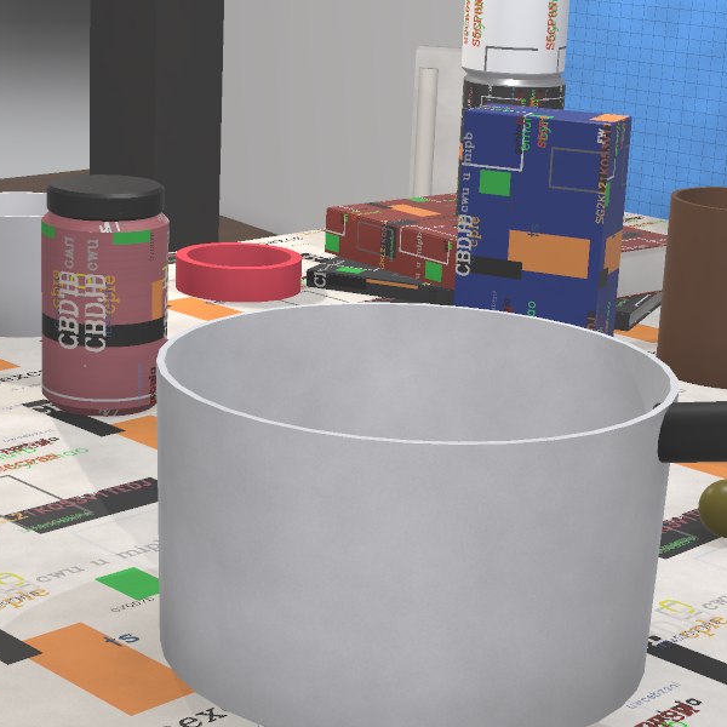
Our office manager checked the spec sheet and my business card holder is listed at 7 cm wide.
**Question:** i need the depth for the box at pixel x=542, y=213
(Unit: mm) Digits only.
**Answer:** 1039

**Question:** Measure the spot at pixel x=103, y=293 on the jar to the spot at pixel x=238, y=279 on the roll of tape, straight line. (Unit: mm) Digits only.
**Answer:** 298

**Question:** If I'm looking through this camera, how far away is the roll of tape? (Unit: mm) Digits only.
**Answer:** 1264

